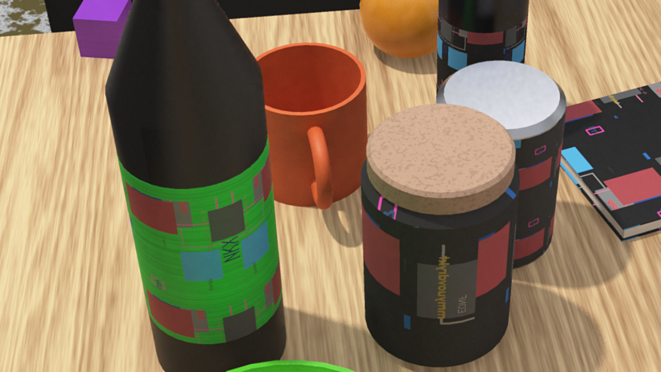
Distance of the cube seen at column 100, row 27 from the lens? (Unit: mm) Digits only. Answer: 918
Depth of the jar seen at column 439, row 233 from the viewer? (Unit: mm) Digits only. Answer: 615
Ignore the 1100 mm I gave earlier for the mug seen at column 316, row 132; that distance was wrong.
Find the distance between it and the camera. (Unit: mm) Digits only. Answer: 748
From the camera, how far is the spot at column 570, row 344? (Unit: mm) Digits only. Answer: 699
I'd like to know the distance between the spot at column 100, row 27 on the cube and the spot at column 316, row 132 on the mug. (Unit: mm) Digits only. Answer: 252
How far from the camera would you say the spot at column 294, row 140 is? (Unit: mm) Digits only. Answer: 762
